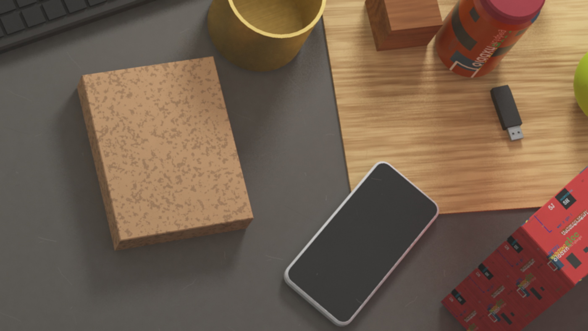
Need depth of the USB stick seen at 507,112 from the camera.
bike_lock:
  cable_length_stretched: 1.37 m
around 2.03 m
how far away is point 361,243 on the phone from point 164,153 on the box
around 0.18 m
